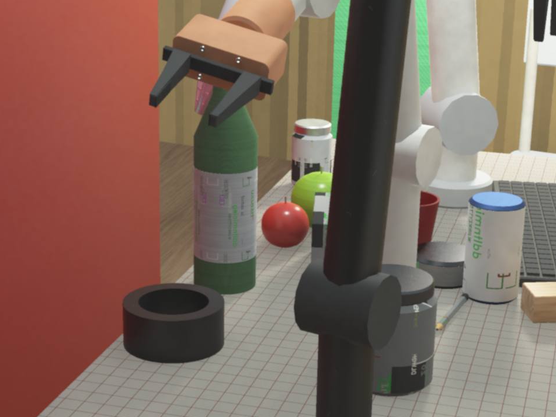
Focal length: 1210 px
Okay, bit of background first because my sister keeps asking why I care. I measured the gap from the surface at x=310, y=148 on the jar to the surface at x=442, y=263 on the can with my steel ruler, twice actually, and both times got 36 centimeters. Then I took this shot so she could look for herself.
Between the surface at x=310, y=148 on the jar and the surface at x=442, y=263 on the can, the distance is 36 centimeters.
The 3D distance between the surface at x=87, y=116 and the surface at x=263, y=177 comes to 207.1 centimeters.
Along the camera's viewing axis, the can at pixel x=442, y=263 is 120.9 centimeters out.
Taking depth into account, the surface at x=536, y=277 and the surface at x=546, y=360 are 17.8 centimeters apart.
